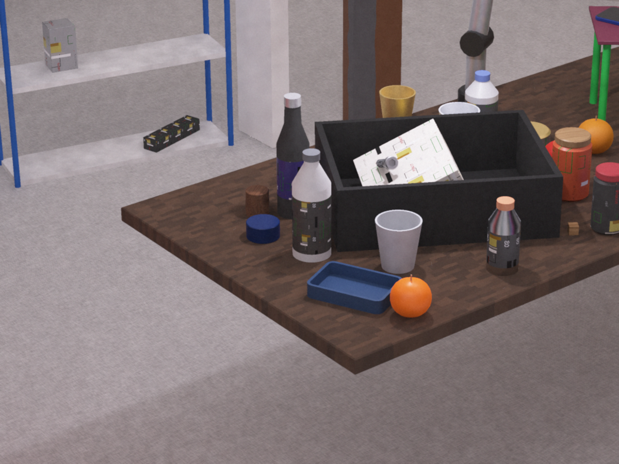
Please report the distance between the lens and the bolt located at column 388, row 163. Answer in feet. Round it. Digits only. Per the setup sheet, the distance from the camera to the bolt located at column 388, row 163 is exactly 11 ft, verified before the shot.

11

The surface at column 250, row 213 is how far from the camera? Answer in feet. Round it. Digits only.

11

